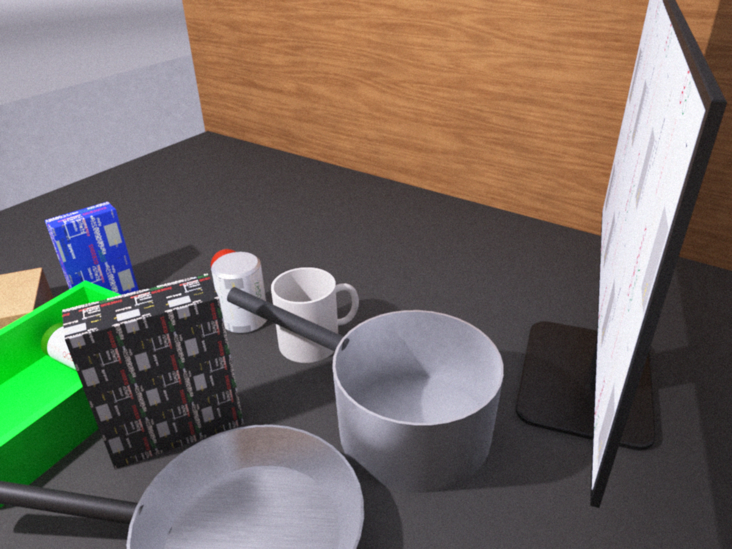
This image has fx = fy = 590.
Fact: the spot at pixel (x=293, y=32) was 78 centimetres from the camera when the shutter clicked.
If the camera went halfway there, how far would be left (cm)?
That would be 39 centimetres.
